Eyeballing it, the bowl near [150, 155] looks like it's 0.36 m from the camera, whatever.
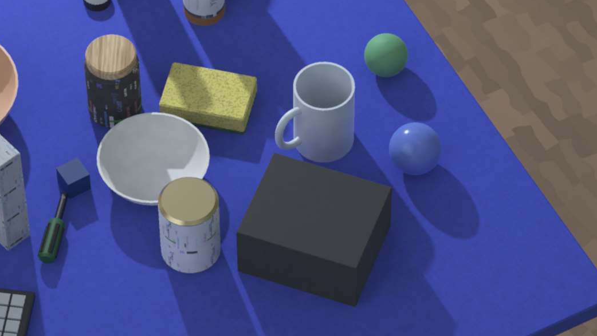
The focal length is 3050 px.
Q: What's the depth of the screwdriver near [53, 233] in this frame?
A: It's 3.8 m away.
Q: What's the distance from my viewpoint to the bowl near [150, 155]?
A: It's about 3.89 m away.
